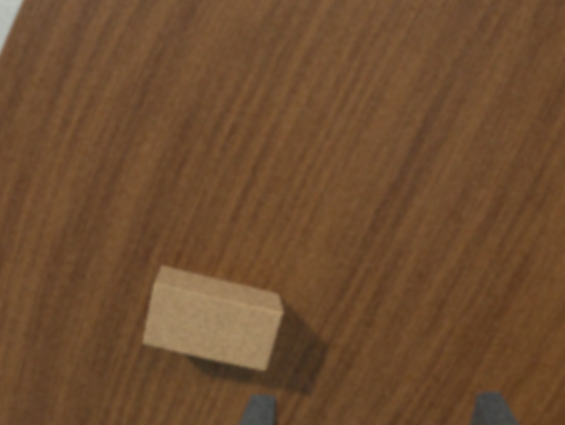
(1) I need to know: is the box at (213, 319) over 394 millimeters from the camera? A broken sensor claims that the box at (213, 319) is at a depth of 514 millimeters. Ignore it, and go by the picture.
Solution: Nope.
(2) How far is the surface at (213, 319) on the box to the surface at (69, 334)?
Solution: Approximately 90 millimeters.
